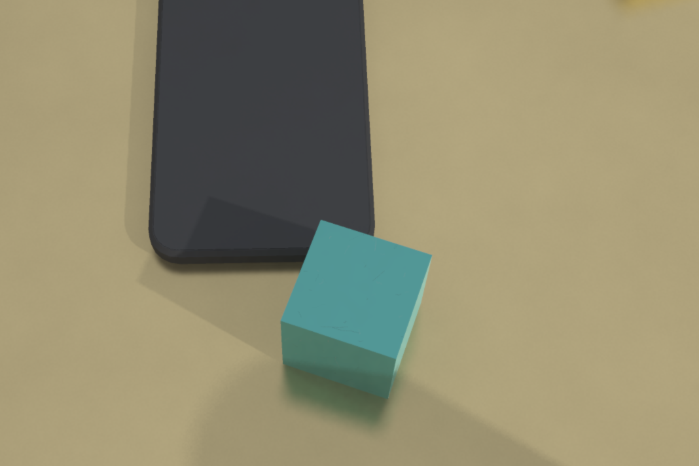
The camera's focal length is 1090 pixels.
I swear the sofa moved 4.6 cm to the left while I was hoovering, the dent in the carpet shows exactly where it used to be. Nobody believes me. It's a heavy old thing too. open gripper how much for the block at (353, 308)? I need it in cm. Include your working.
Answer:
Depth ~ 32.4 cm
Edges: (293, 288), (412, 327)
Size in pixels = sqrt((412 - 293)**2 + (327 - 288)**2) = 125 px
Physical size = depth * size in pixels / focal length = 32.4 * 125 / 1090 = 3.7 cm
